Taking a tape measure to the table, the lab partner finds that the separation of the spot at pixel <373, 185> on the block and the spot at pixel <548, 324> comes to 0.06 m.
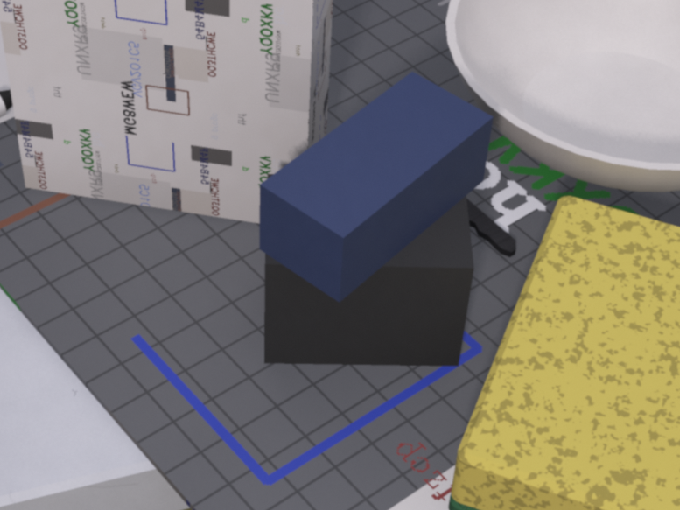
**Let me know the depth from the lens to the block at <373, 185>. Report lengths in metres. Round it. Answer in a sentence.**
The block at <373, 185> sits 0.35 m from the camera.

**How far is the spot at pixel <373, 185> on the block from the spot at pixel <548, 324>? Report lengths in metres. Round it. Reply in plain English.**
Straight-line distance, the spot at pixel <373, 185> on the block to the spot at pixel <548, 324>: 0.06 m.

